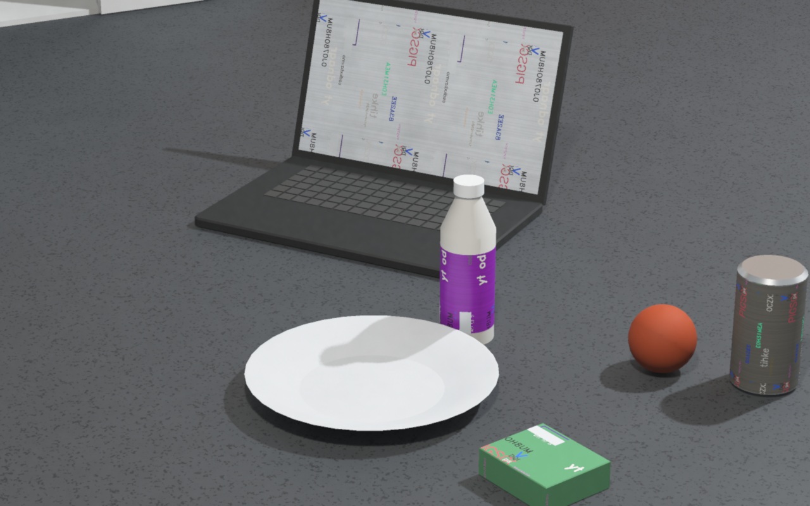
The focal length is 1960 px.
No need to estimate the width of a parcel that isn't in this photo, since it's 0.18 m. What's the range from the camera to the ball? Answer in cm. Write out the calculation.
True size ≈ 6.5 cm
Edge pixels: (638, 314), (686, 362)
Size in pixels = √((686 − 638)² + (362 − 314)²) = 68 px
Depth = focal length × true size ÷ size in pixels = 1960 × 6.5 ÷ 68 = 187.4 cm
